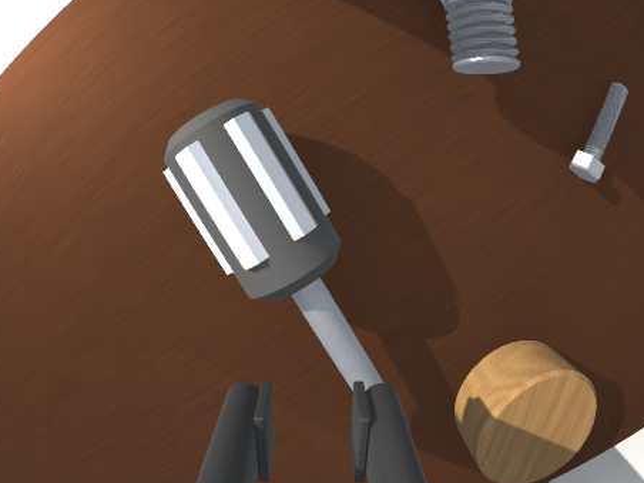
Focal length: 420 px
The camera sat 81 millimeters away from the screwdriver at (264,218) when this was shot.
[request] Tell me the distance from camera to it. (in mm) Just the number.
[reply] 81
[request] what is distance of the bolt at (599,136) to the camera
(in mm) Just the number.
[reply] 99
